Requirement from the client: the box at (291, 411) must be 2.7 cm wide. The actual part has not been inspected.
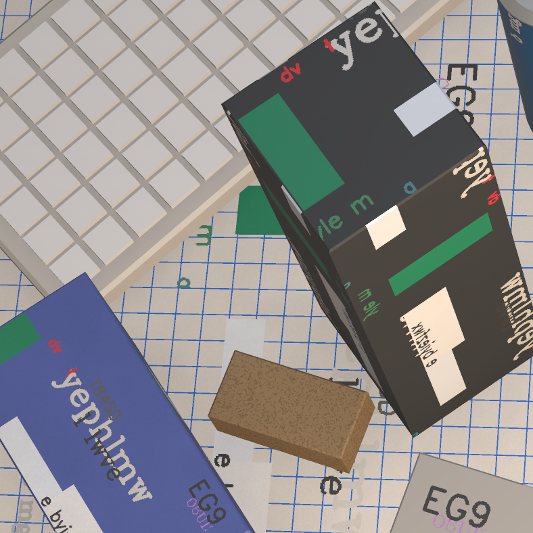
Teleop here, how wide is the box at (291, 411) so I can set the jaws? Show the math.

Distance ~ 116.0 cm
Opposite edges: (278, 450), (304, 372)
Span in pixels = sqrt((304 - 278)**2 + (450 - 372)**2) = 82 px
Focal length ~ 2770 px
Physical span = distance * span in pixels / focal length = 116.0 * 82 / 2770 = 3.4 cm
